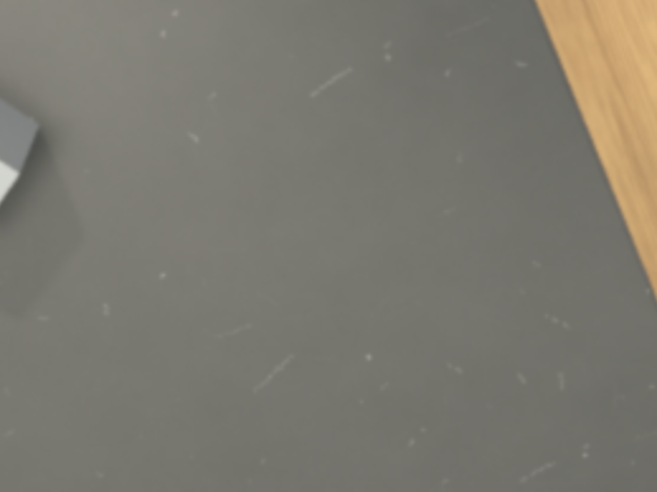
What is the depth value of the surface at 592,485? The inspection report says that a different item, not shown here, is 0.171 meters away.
0.402 meters

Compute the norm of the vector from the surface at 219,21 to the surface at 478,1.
0.077 meters

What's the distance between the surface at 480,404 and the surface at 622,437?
0.059 meters

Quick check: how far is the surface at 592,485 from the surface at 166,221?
0.2 meters

